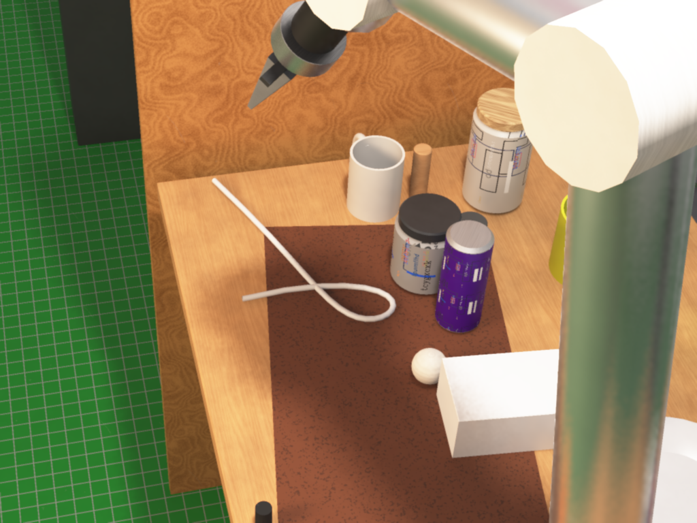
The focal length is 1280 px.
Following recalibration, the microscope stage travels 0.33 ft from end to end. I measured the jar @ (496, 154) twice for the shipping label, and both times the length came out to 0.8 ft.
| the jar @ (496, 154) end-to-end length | 0.8 ft |
